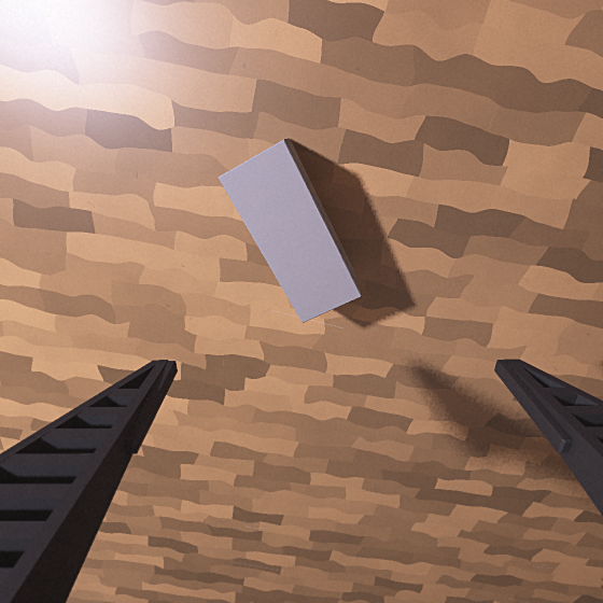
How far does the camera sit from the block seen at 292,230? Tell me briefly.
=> Estimated at 16.6 centimeters.
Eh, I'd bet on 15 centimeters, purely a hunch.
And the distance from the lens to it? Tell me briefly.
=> The camera is 16.6 centimeters from the block seen at 292,230.
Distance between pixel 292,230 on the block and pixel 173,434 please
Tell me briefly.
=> It's about 18.6 centimeters.
